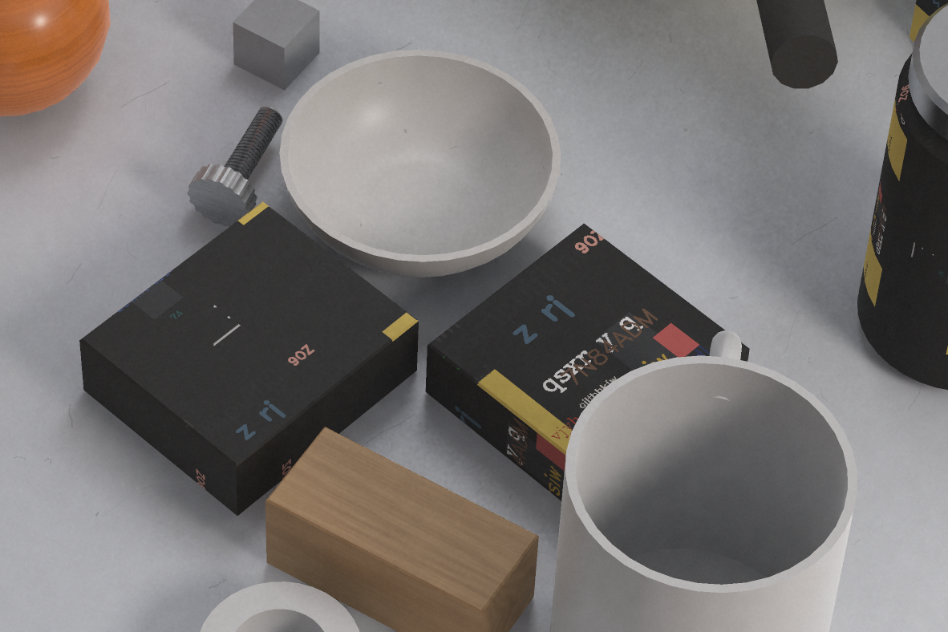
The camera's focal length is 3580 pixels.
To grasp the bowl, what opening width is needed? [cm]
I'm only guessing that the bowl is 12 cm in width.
9.9
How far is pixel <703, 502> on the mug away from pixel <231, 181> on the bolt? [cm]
21.5
